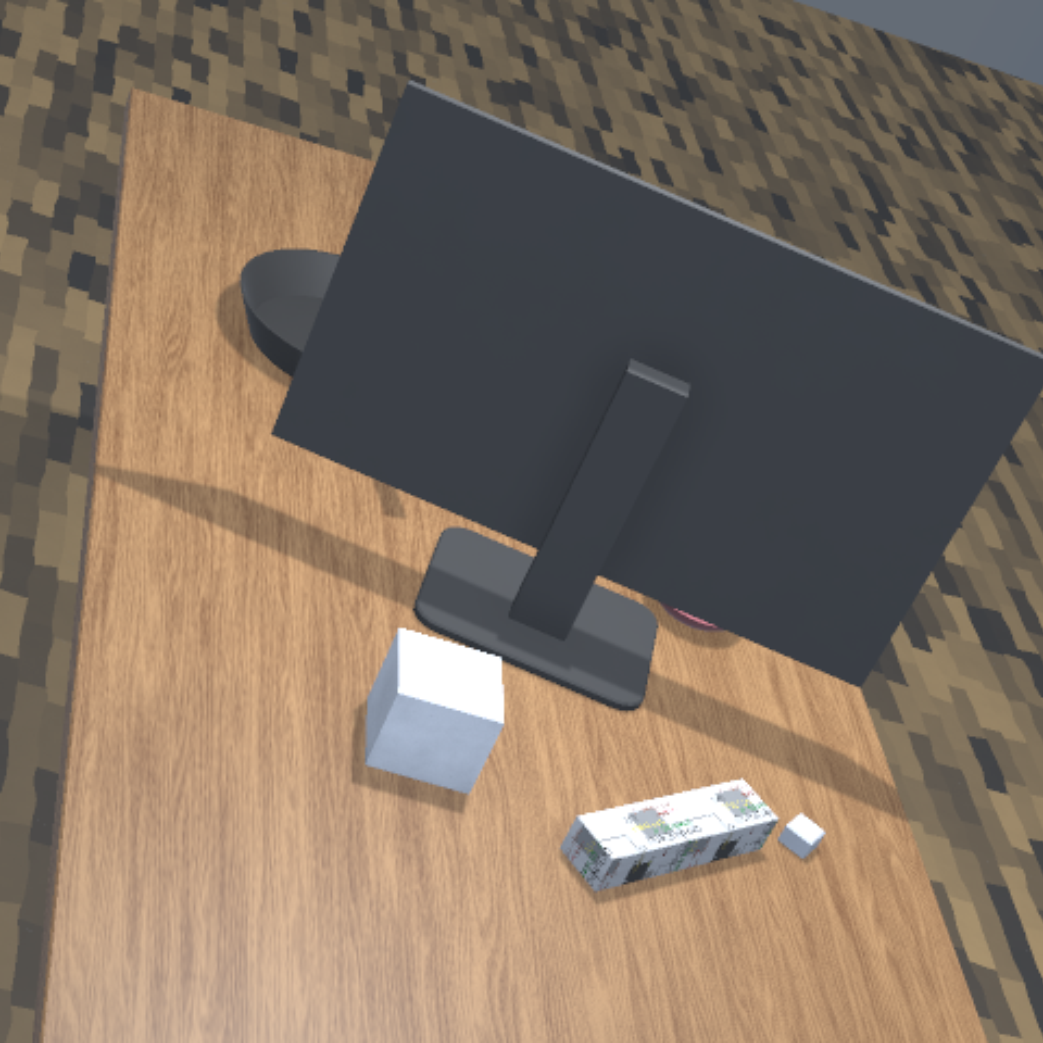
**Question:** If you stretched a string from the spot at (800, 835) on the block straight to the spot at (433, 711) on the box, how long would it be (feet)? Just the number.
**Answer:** 1.2

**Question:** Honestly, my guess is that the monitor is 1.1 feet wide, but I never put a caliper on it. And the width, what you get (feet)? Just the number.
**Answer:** 1.9

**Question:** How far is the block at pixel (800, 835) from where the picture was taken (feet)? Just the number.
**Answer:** 6.1

